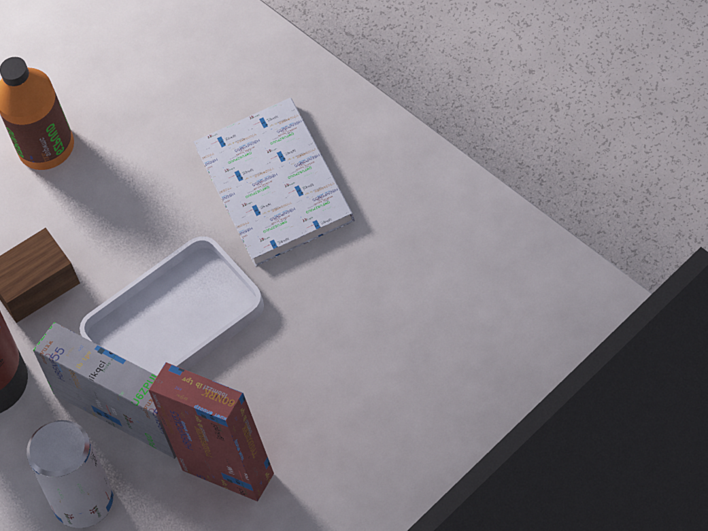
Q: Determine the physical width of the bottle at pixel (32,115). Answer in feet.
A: ~0.2 feet
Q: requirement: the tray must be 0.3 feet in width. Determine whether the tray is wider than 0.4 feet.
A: yes
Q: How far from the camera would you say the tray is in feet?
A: ~13.2 feet
